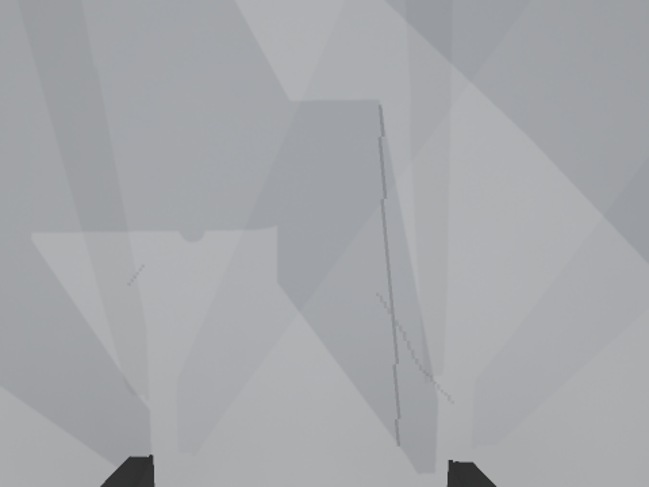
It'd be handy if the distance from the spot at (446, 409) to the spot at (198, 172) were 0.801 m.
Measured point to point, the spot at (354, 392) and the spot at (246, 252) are 0.041 m apart.
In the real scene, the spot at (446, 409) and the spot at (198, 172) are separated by 0.078 m, point to point.
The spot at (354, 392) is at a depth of 0.127 m.
